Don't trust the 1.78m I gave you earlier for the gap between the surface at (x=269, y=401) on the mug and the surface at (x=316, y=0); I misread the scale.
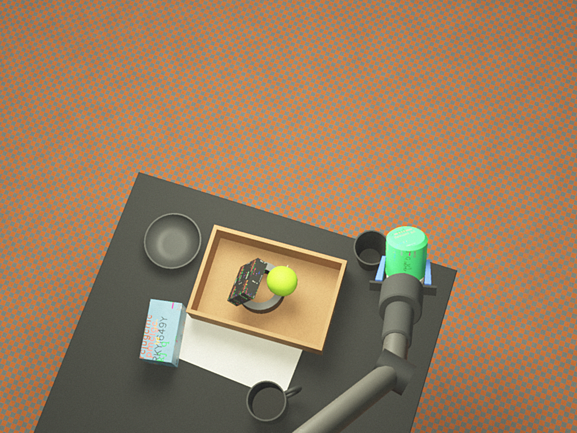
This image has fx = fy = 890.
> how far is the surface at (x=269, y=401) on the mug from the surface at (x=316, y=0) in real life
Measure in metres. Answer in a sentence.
The vector from the surface at (x=269, y=401) on the mug to the surface at (x=316, y=0) has a length of 1.46m.
